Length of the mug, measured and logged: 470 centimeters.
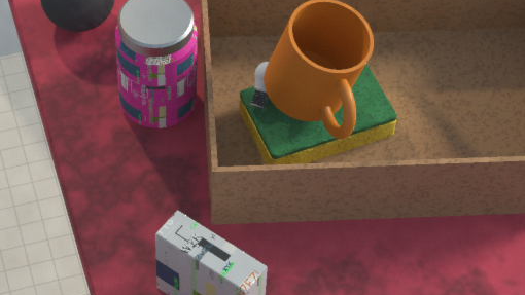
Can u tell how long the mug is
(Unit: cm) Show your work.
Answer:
470 centimeters can't be right, so I'll go by the picture.
Depth: about 123.2 cm
Edge pixels: (299, 119), (352, 8)
Apparent size = sqrt((352 - 299)^2 + (119 - 8)^2) = 123 px
Focal length: about 1530 px
True size = depth * apparent size / focal length = 123.2 * 123 / 1530 = 9.9 cm
